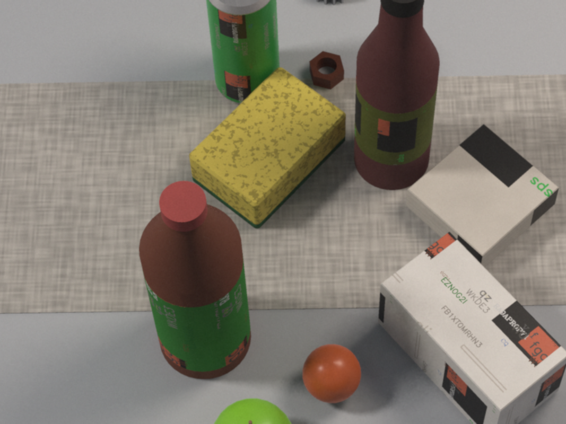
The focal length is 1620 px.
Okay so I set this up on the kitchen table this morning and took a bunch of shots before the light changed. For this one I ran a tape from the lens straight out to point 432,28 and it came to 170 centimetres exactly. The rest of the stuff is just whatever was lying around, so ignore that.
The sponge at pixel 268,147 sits 157.7 centimetres from the camera.
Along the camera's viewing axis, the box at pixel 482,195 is 156.3 centimetres out.
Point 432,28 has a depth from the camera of 170 centimetres.
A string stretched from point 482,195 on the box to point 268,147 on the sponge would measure 21.3 centimetres.
